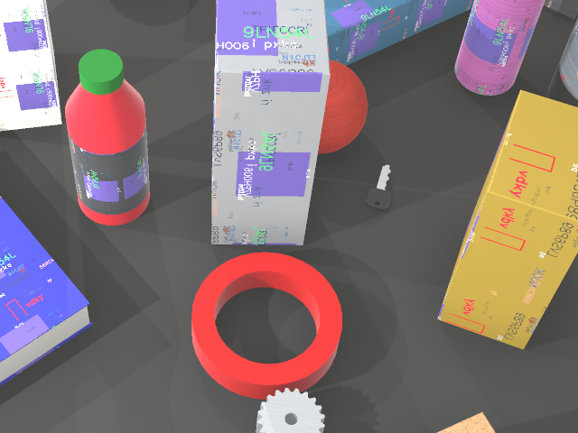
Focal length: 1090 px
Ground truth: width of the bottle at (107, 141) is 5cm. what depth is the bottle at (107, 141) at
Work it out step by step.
Real size = 5.0 cm (your figure)
Edges: (70, 142), (146, 131)
Size in pixels = √((146 − 70)² + (142 − 131)²) = 77 px
Depth = focal length × real size ÷ size in pixels = 1090 × 5.0 ÷ 77 = 70.8 cm
